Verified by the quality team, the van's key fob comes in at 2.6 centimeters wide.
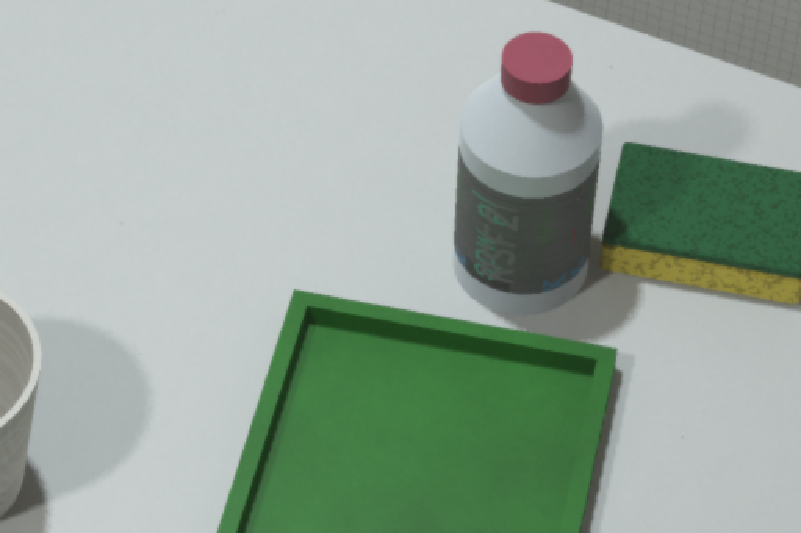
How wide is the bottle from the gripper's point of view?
6 centimeters
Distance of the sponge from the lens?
124 centimeters
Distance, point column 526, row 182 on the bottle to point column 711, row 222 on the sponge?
12 centimeters
